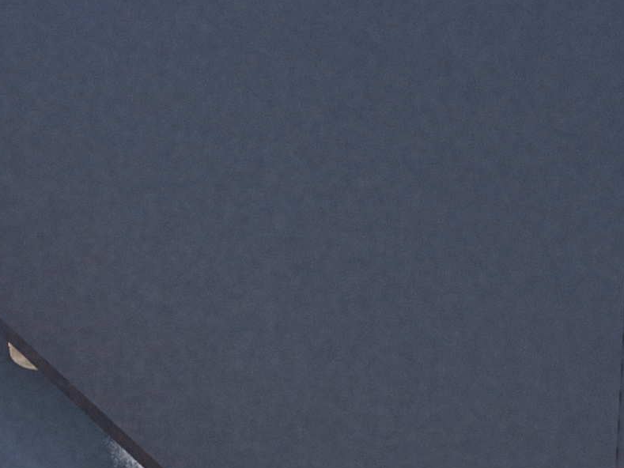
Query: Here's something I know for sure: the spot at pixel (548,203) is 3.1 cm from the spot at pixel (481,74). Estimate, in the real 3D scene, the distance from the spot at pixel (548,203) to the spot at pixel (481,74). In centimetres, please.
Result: 3.1 cm.
